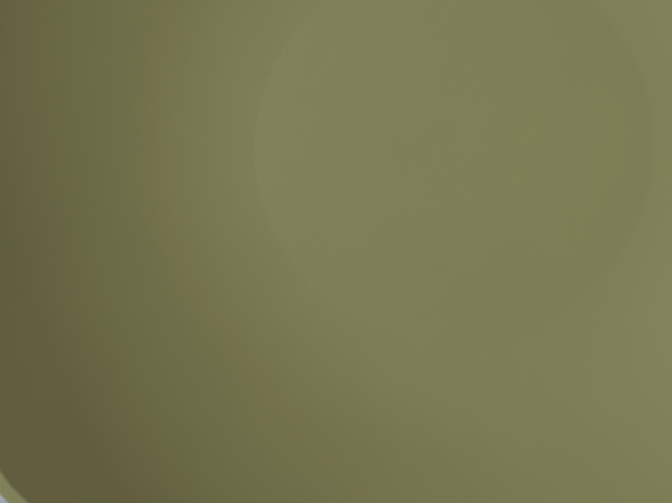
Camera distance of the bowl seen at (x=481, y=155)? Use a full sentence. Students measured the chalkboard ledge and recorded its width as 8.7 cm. The distance from the camera to the bowl seen at (x=481, y=155) is 17.9 cm.
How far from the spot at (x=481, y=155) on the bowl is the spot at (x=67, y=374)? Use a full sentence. The segment joining the spot at (x=481, y=155) on the bowl and the spot at (x=67, y=374) has a length of 9.1 cm.
